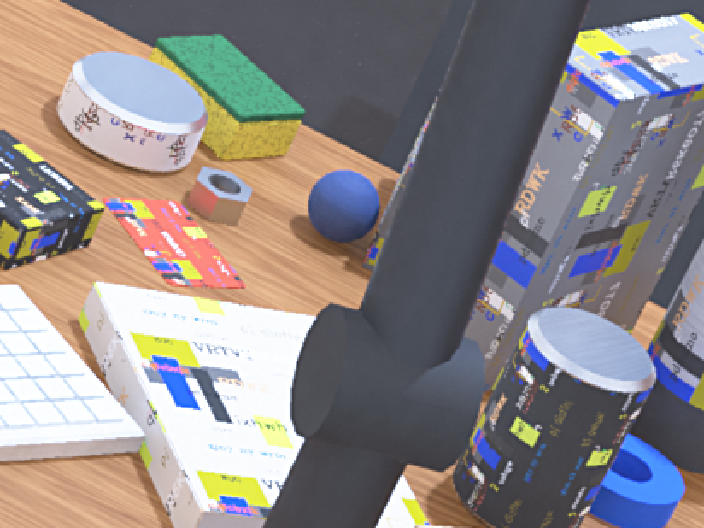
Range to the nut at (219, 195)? 2.11 m
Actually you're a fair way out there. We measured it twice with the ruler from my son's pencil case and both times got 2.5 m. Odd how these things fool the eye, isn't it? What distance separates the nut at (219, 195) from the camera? 2.5 m
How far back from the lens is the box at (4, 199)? 2.35 m
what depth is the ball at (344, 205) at 2.52 m
